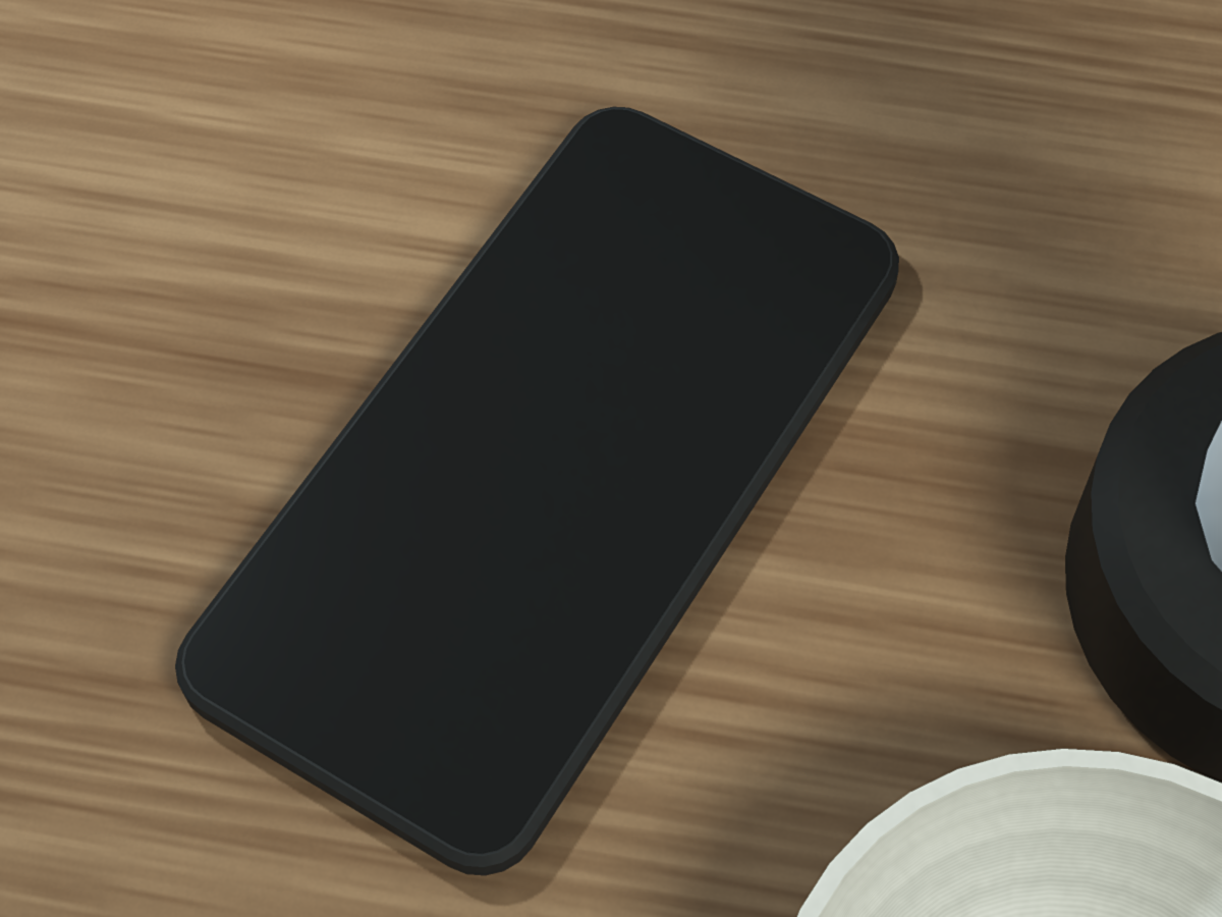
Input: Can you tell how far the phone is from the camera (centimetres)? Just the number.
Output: 41.2
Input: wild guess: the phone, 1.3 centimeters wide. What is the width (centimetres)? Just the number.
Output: 7.6
